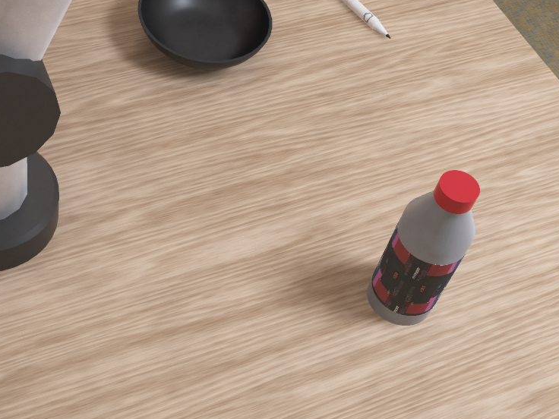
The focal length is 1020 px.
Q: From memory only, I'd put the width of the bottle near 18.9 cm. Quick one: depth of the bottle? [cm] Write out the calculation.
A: Actual size ≈ 5.4 cm
Edges: (394, 230), (459, 263)
Apparent size = sqrt((459 - 394)^2 + (263 - 230)^2) = 73 px
Depth = focal length * actual size / apparent size = 1020 * 5.4 / 73 = 75.5 cm
